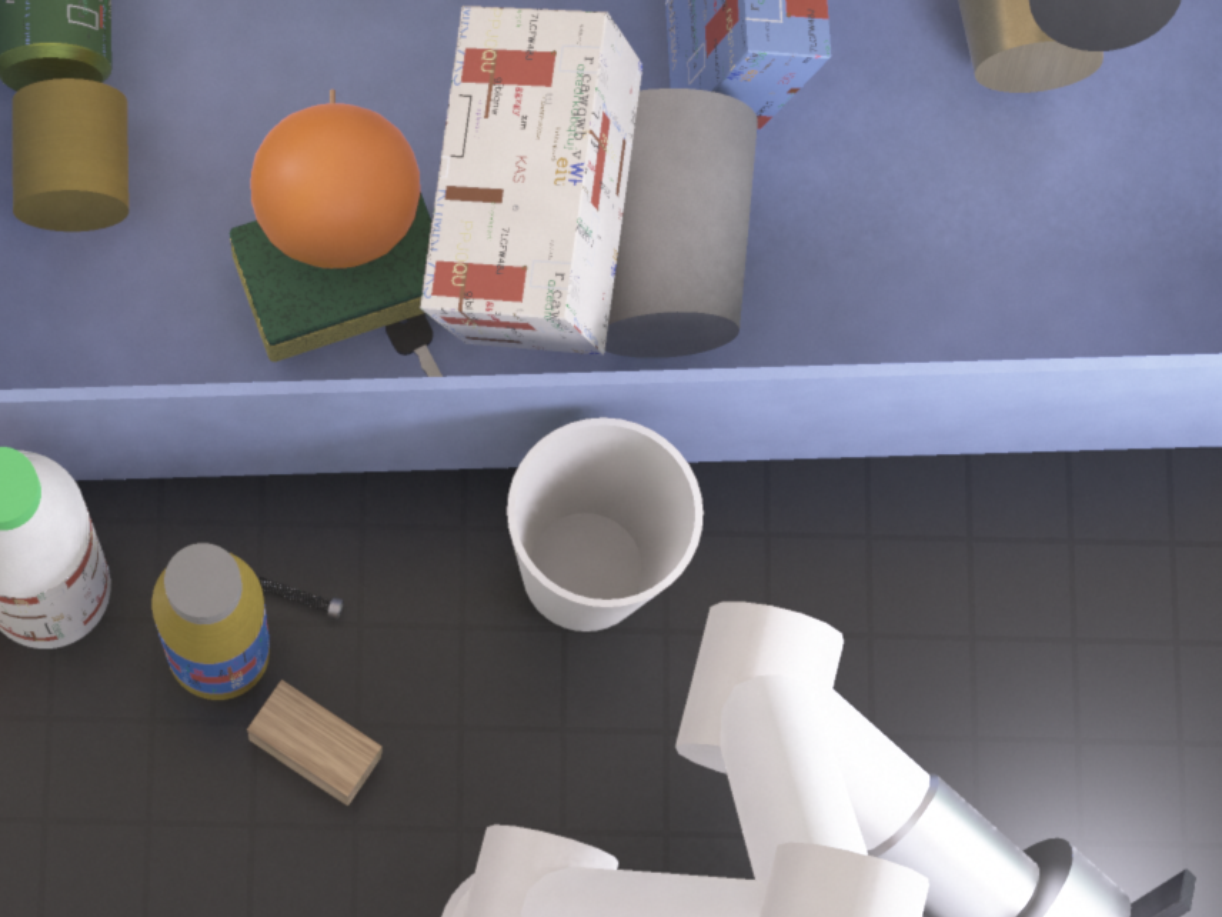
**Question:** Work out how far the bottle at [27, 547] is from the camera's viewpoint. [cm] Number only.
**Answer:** 108.5

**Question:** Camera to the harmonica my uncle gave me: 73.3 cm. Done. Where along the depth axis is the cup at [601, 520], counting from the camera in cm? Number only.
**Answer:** 122.7

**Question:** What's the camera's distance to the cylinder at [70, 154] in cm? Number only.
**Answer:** 120.8

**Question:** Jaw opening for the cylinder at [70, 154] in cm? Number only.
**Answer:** 5

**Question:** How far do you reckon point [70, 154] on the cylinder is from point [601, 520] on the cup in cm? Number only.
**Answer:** 28.3

